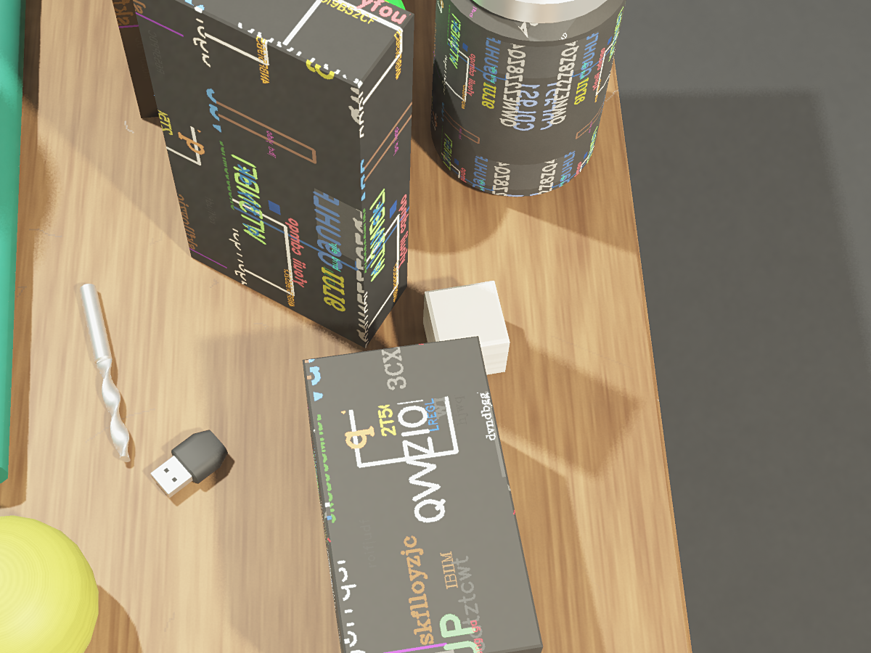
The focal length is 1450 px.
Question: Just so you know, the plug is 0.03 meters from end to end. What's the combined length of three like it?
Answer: 0.09 meters

